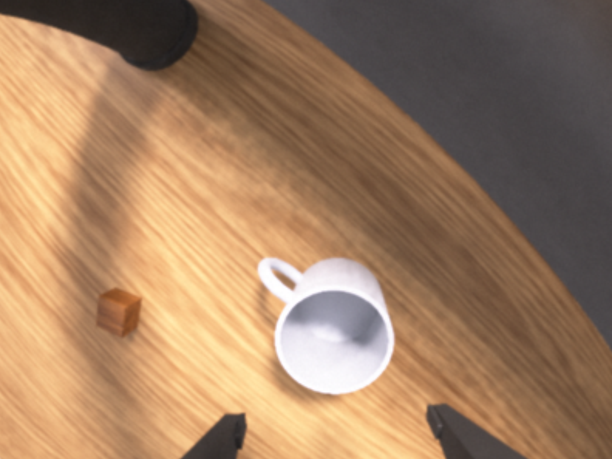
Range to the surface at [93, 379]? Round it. Roughly 0.42 m
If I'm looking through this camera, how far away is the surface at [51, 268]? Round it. Roughly 0.4 m
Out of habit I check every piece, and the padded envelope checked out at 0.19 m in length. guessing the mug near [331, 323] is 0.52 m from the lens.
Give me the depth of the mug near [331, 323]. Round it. Roughly 0.37 m
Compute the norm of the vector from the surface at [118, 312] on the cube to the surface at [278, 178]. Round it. Roughly 0.21 m
